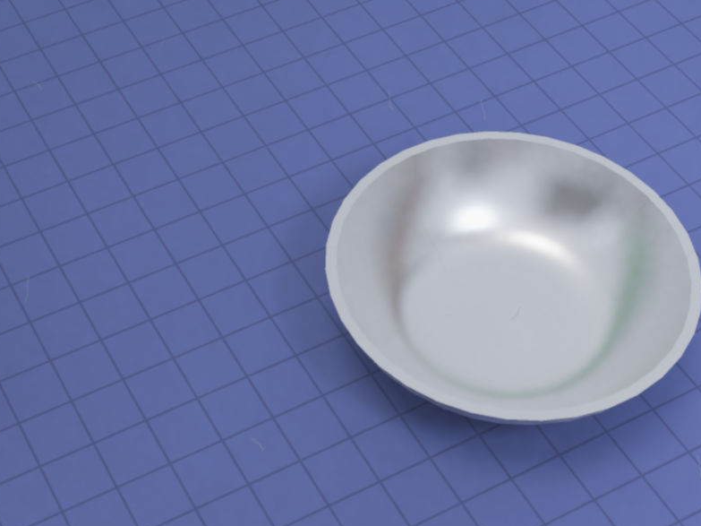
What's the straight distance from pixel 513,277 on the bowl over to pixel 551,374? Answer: about 36mm
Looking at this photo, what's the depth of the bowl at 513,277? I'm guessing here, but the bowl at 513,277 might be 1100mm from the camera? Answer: about 428mm
